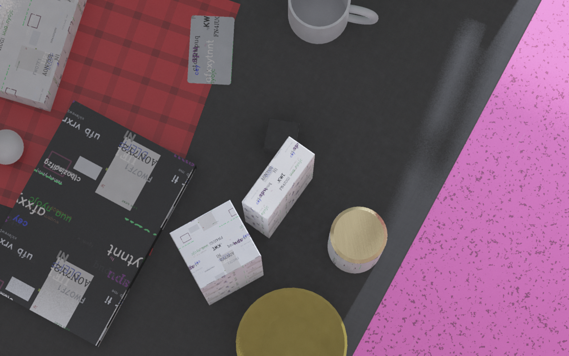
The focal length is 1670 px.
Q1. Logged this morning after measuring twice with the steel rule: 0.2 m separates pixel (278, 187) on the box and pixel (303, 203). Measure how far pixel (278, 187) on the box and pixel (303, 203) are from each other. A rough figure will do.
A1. 0.2 m

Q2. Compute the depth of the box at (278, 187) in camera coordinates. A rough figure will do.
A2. 2.1 m

